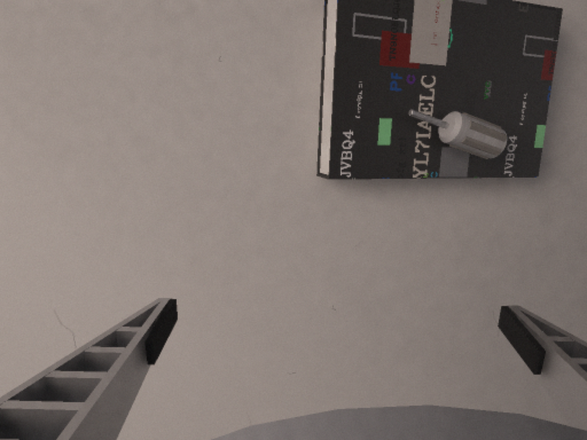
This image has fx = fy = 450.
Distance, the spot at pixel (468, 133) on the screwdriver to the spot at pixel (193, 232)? ~19.6 cm
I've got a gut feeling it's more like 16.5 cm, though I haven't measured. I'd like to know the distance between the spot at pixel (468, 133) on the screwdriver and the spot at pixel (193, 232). ~19.6 cm
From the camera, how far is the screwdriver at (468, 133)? ~30.3 cm
